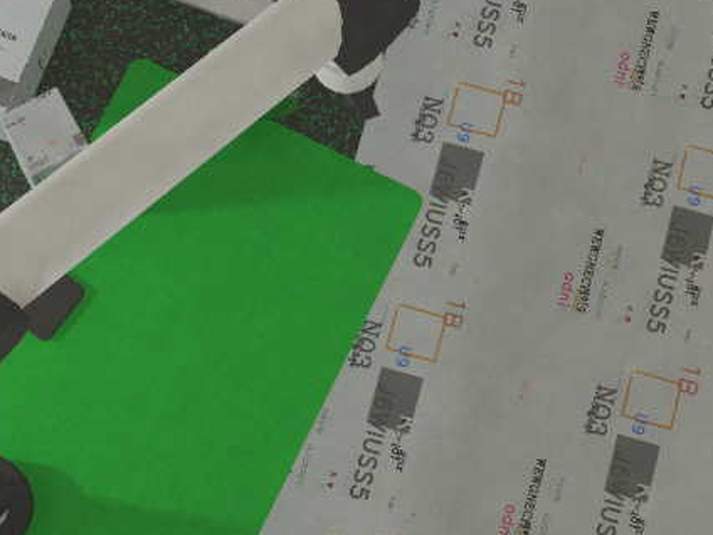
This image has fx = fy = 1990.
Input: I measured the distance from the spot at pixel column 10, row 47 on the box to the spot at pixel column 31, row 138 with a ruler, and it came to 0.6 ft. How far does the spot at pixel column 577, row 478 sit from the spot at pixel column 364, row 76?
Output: 4.3 ft
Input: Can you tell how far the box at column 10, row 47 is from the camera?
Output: 7 ft
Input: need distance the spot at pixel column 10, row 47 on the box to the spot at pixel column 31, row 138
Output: 0.6 ft
